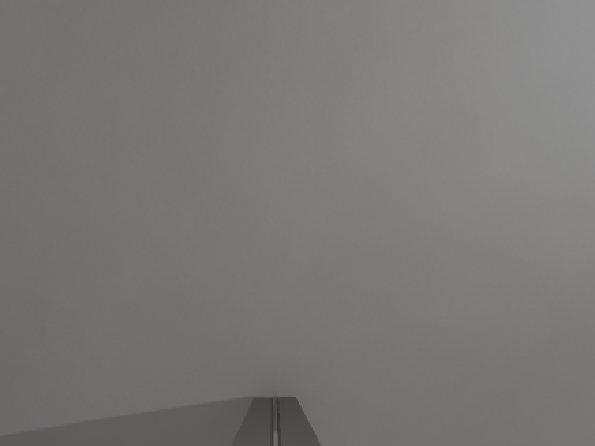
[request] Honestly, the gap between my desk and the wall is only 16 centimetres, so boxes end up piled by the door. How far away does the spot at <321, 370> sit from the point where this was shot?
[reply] Its depth is about 12.2 centimetres.
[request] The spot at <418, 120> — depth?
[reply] The spot at <418, 120> sits about 10.9 centimetres away.
